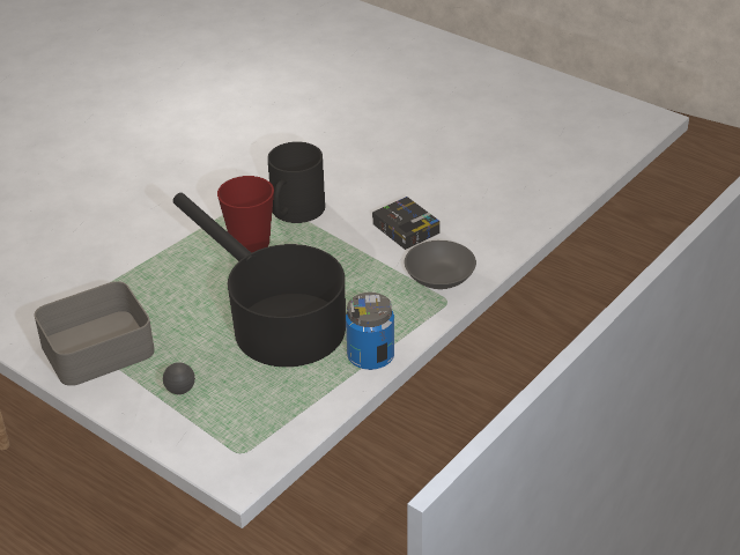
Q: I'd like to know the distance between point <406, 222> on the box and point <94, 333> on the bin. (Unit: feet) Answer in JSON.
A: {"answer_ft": 1.7}
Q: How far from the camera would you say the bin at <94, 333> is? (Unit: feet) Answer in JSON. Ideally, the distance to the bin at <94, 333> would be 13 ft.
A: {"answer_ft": 6.5}
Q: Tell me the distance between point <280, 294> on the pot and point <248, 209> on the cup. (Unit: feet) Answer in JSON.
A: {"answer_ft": 0.5}
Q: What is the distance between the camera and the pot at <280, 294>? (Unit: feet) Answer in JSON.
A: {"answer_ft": 6.7}
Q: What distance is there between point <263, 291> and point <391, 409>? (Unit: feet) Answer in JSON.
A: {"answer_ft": 4}
